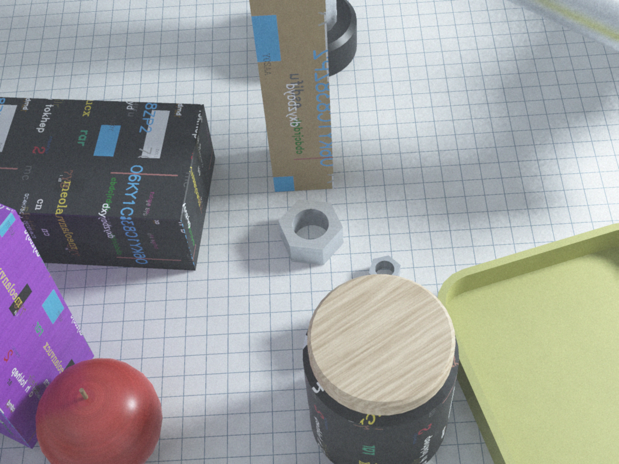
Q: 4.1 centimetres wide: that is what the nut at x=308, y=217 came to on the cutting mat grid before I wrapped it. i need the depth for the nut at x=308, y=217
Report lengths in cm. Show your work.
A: Actual span ≈ 4.1 cm (your figure)
Edges: (280, 229), (342, 235)
Span in pixels = √((342 - 280)² + (235 - 229)²) = 62 px
Focal length ≈ 960 px
Depth = focal length × actual span / span in pixels = 960 × 4.1 / 62 = 63.5 cm
